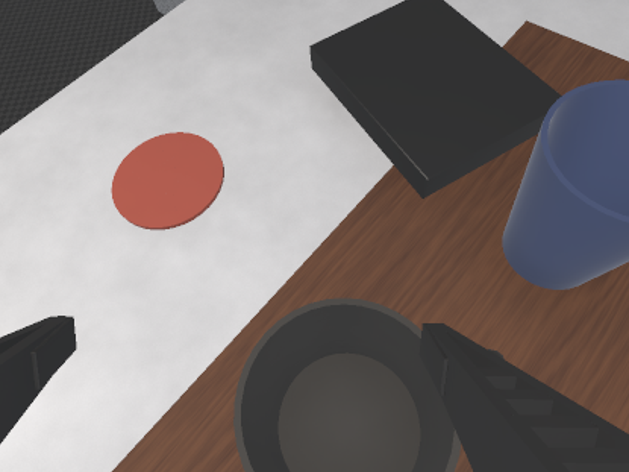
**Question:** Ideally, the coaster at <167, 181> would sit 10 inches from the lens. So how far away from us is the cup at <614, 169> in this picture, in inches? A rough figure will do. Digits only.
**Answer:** 11

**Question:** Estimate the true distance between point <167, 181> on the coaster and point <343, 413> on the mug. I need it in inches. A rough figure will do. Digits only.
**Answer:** 9

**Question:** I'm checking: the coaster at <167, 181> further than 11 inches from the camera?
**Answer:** yes

